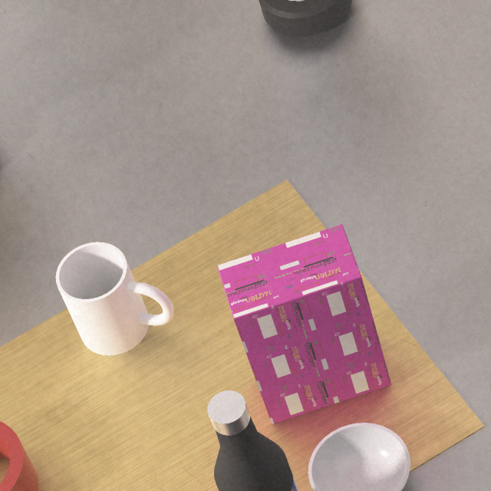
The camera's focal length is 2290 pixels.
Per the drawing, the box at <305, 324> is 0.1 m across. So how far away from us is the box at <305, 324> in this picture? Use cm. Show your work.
Physical size = 10.0 cm, as given
Edge pixels: (243, 345), (368, 303)
Size in the image = √((368 - 243)² + (345 - 303)²) = 132 px
Distance from the camera = focal length × physical size / size in the image = 2290 × 10.0 / 132 = 173.5 cm
